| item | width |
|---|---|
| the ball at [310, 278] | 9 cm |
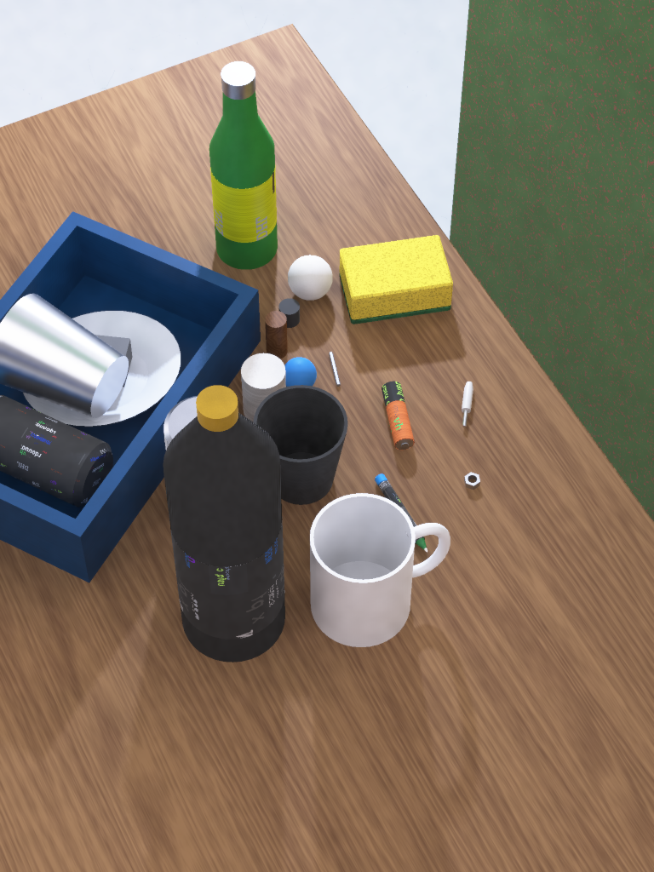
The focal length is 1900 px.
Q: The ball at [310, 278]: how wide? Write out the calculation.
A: Actual size ≈ 9.0 cm (your figure)
There's nothing to calculate: the width is 9.0 cm.
